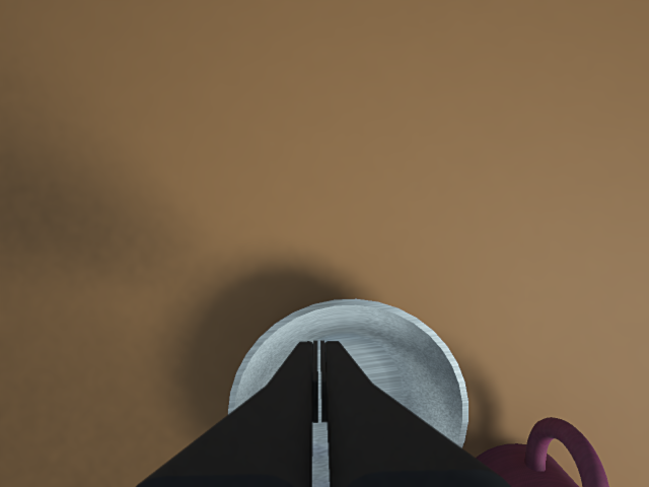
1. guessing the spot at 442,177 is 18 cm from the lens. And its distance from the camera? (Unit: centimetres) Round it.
22 cm.
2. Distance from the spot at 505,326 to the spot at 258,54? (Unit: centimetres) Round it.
20 cm.
